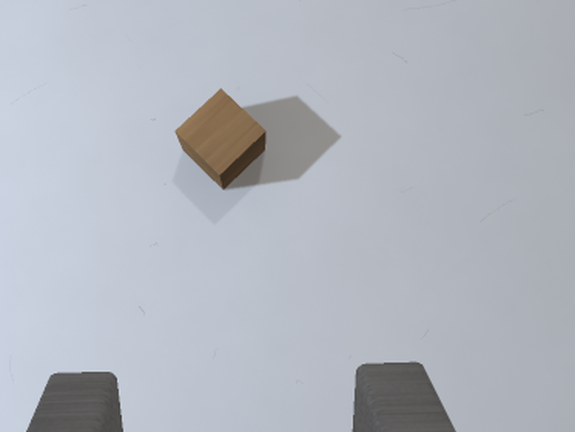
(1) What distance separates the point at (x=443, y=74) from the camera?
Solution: 38.2 cm
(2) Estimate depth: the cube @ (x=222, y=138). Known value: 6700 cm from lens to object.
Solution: About 32.9 cm, going by the photo. Is 6700 cm a typo?
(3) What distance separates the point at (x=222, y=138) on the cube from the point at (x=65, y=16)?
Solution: 15.3 cm
